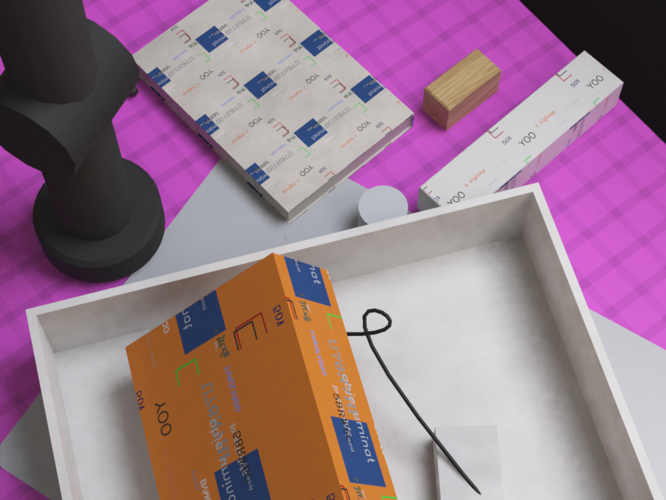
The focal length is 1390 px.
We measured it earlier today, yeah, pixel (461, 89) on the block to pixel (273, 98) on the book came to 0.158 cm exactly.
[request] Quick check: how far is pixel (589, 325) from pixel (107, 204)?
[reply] 0.372 metres
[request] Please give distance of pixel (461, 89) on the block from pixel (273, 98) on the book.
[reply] About 0.158 metres, going by the photo. Is 0.158 cm a typo?
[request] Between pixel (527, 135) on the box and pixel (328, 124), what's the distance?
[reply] 0.165 metres
